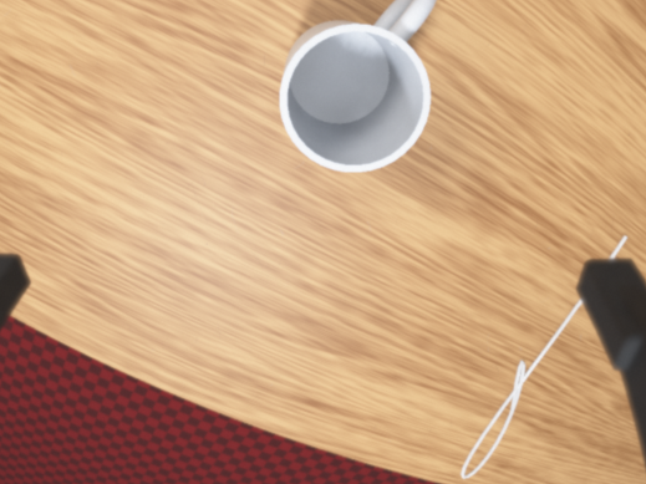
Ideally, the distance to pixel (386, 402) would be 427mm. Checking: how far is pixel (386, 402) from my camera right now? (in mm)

roughly 420mm

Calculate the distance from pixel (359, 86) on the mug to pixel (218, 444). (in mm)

roughly 1542mm

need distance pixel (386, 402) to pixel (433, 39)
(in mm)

roughly 290mm

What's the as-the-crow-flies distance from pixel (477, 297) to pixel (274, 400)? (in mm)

roughly 184mm

